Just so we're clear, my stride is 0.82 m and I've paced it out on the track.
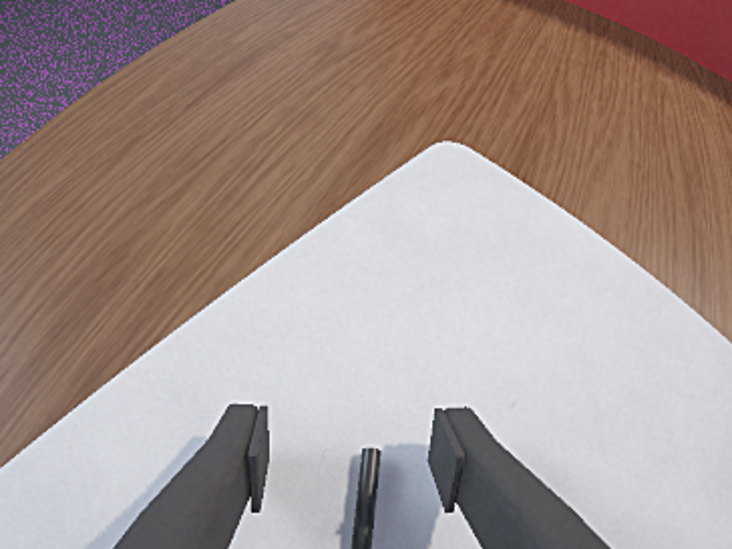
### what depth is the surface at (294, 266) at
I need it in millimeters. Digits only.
180

